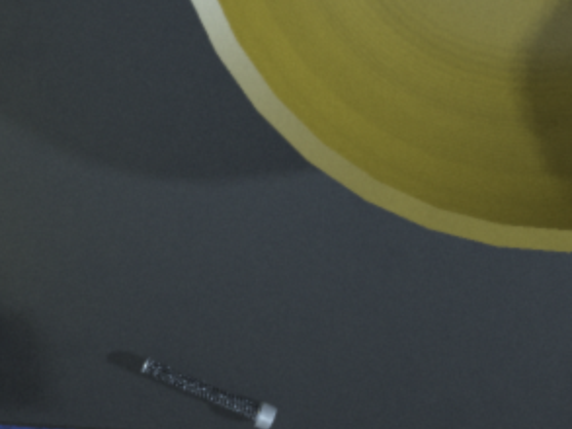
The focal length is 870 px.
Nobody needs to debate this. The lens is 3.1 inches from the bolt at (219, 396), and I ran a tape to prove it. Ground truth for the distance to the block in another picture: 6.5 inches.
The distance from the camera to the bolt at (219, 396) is 3.1 inches.
